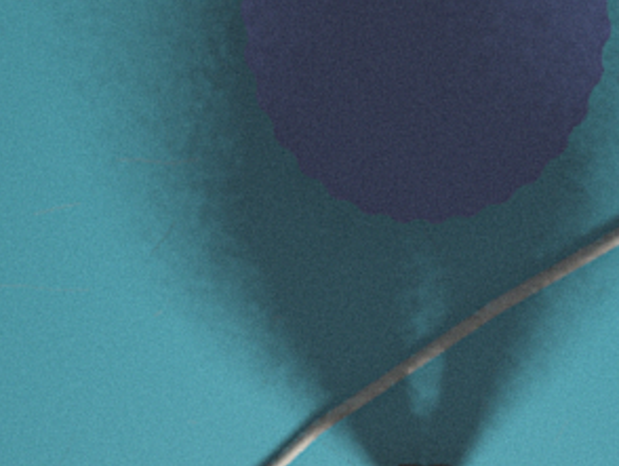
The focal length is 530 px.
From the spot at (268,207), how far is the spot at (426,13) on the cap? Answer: 5.1 centimetres
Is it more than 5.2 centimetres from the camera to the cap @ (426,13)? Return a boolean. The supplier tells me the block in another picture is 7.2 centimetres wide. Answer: True
